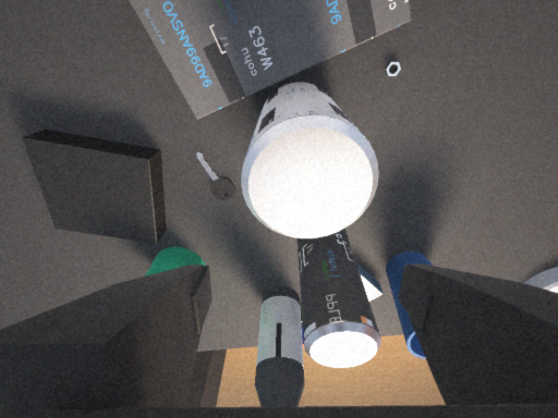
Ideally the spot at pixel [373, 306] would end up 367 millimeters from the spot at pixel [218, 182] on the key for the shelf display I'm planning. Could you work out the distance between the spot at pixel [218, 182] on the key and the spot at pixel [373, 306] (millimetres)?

271 millimeters.

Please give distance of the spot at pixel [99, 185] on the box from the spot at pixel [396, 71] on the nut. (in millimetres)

268 millimeters.

